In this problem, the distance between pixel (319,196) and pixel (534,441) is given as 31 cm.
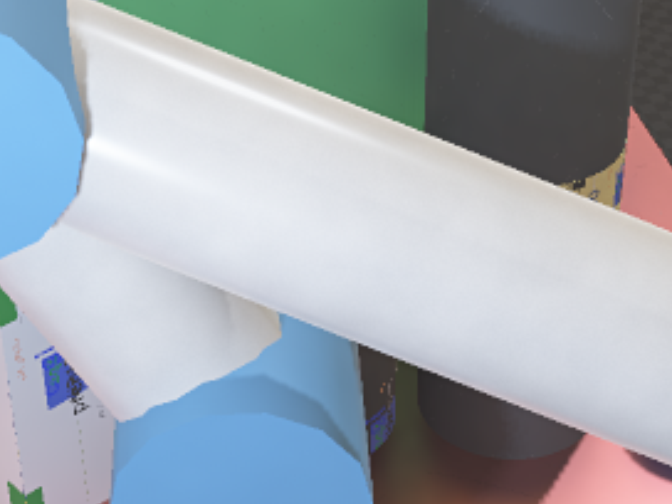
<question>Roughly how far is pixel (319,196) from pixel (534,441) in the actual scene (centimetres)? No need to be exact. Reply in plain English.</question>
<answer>You said it's 31 cm.</answer>
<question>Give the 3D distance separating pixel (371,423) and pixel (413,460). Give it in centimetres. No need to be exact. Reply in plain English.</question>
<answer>3 cm</answer>
